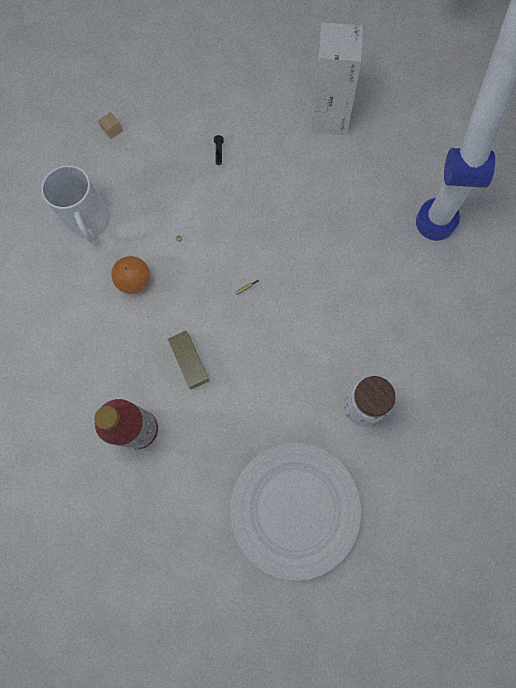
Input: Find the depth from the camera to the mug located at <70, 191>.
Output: The z-distance from the camera to the mug located at <70, 191> is 0.988 m.
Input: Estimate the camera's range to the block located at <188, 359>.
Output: The block located at <188, 359> has a depth from the camera of 0.927 m.
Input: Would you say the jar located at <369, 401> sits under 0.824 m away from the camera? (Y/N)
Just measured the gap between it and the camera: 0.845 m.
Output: N
